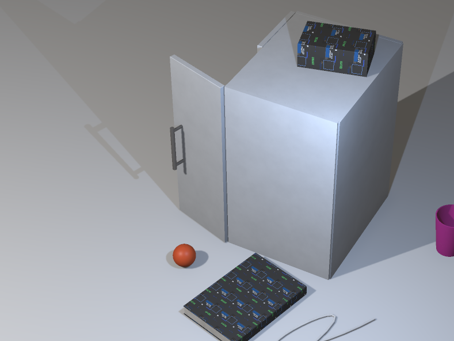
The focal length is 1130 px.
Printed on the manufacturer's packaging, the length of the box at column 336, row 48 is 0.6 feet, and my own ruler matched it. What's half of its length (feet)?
That comes to 0.3 feet.
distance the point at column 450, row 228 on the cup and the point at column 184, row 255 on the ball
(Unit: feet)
I get 2.3 feet.
